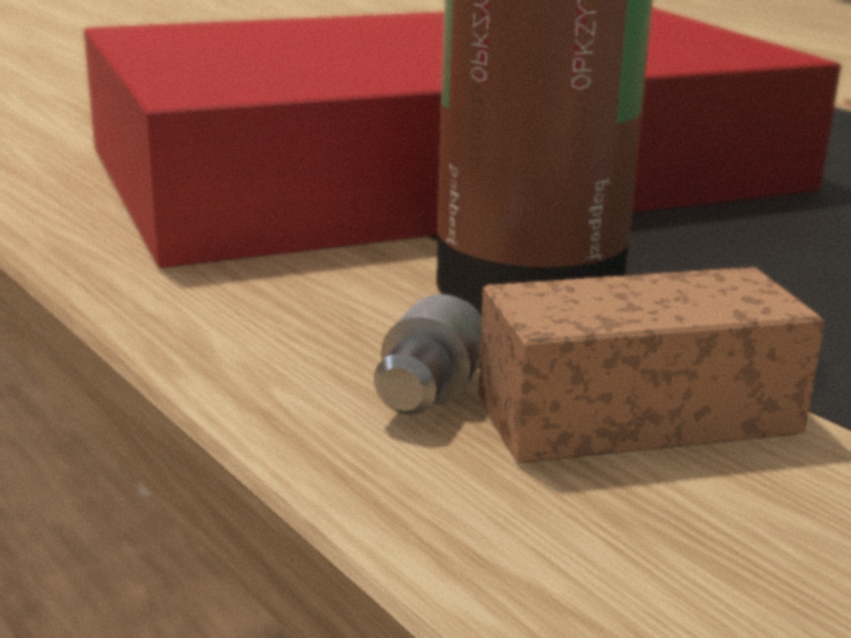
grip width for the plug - 0.8 in
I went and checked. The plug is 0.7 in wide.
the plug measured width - 0.7 in
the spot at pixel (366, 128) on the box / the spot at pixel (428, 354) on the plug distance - 3.8 in
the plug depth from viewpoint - 8.4 in
